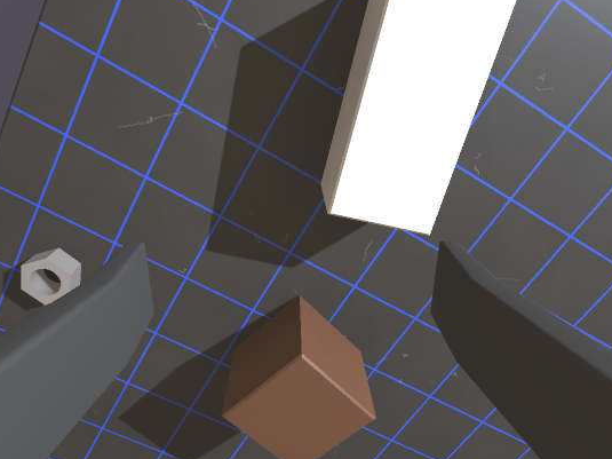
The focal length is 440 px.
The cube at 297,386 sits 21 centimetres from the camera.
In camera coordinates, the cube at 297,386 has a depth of 21 centimetres.
